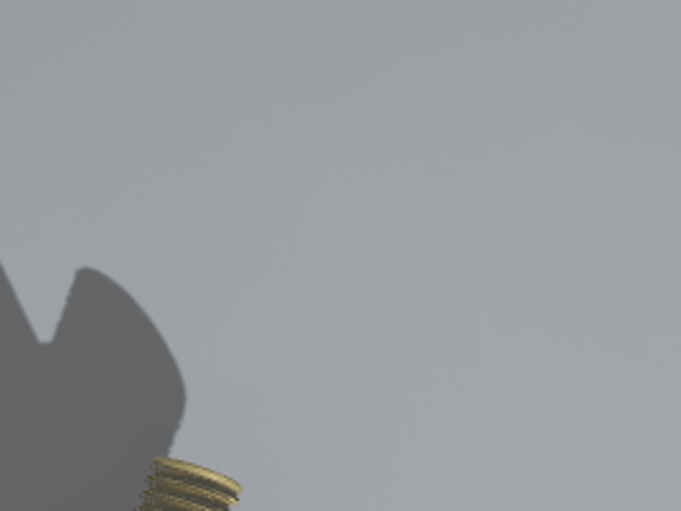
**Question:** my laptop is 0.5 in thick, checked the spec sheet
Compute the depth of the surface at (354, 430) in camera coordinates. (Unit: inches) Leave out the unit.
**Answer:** 6

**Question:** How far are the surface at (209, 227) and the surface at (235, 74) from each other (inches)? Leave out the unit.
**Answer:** 1

